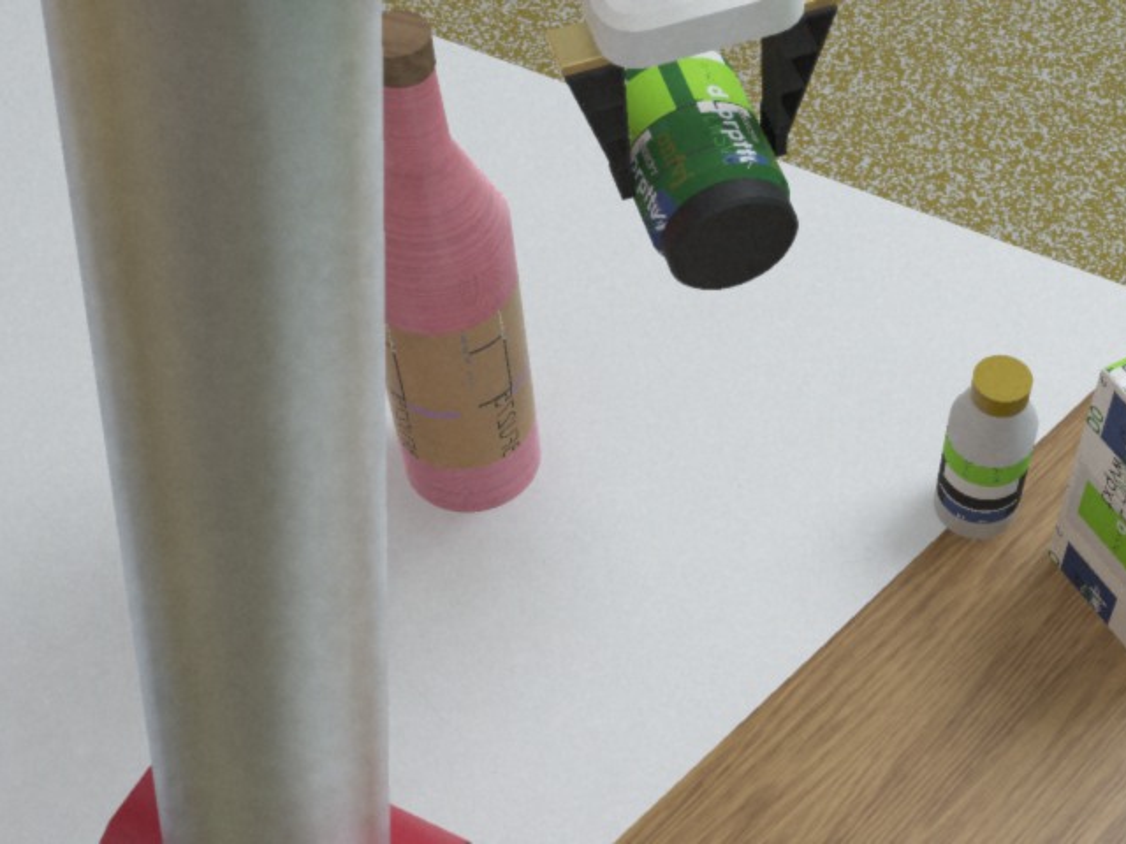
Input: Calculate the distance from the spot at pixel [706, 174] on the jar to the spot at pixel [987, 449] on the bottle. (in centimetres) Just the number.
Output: 22
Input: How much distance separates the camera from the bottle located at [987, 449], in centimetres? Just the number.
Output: 86.7
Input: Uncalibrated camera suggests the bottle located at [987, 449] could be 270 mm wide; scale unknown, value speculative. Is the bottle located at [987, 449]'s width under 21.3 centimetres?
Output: Yes
